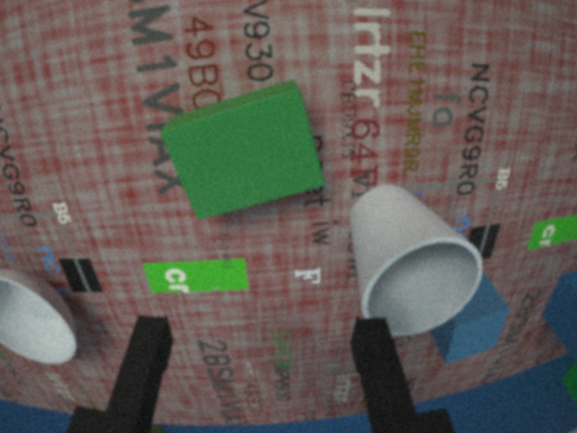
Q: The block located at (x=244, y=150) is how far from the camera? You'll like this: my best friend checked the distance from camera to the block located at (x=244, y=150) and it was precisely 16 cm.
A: You said it's 16 cm.
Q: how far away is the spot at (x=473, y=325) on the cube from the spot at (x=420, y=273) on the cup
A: I get 6.6 cm.
